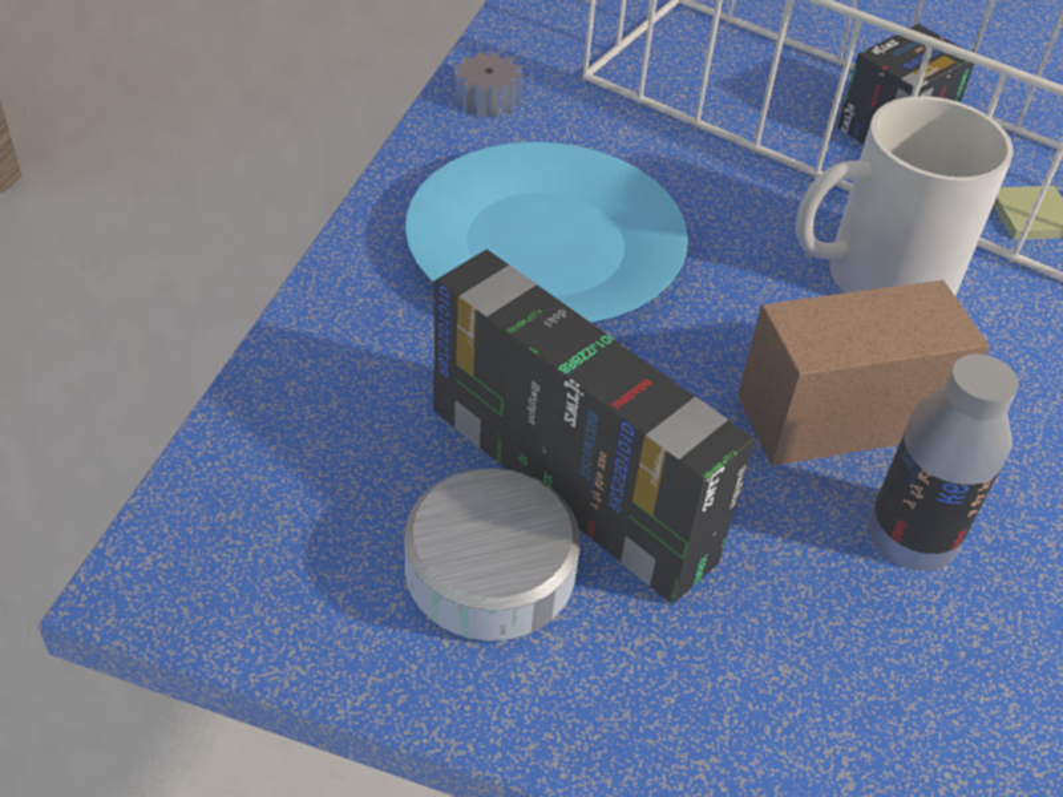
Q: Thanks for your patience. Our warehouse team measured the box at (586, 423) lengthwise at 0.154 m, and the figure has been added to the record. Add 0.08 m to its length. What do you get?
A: 0.234 m
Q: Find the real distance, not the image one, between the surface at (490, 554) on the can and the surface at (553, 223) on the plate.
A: Roughly 0.236 m
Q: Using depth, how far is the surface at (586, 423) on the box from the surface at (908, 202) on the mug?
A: Roughly 0.211 m
